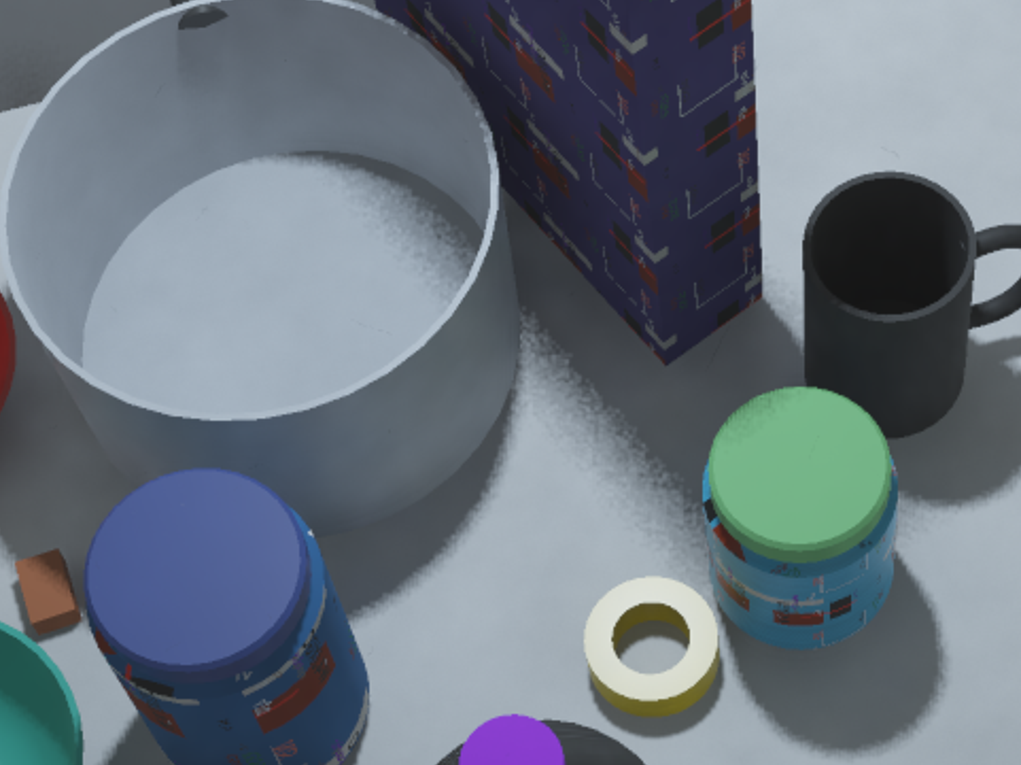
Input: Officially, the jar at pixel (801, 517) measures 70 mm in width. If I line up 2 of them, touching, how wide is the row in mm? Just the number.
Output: 140
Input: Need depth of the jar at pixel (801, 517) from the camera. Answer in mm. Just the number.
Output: 1002
